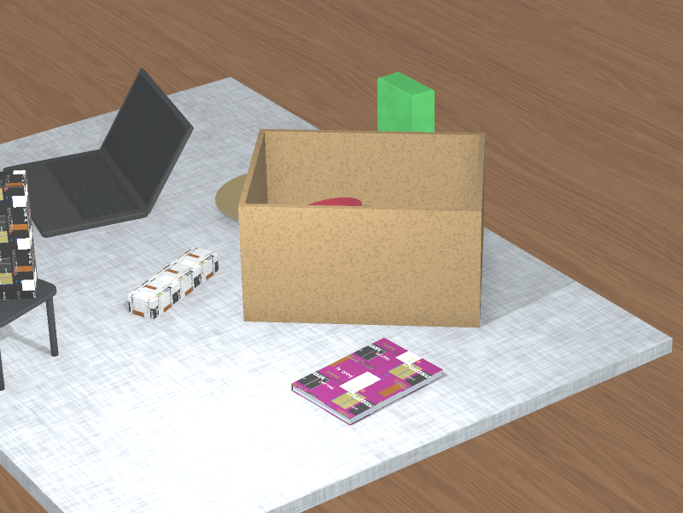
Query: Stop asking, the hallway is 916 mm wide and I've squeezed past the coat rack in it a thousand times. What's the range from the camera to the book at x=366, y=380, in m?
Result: 3.16 metres, roughly.
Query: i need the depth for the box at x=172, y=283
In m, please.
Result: 3.4 metres from the camera.
